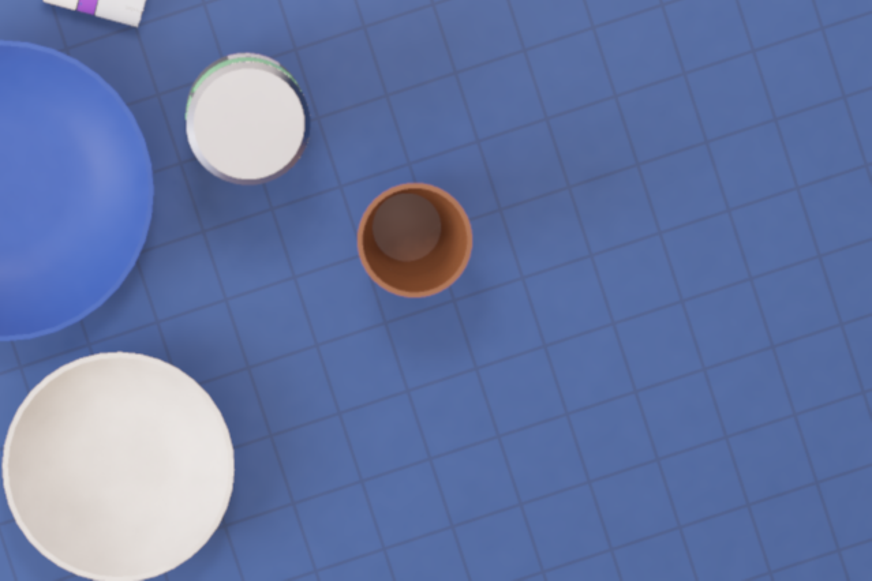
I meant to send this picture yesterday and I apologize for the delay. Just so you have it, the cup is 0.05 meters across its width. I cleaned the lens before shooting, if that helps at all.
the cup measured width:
0.05 meters
